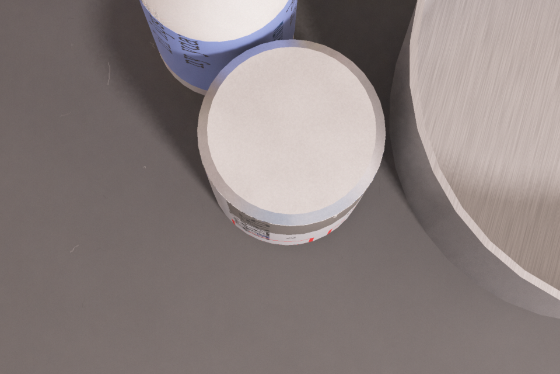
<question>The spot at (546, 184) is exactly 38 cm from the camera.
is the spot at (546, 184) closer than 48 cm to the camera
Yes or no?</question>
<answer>Yes</answer>
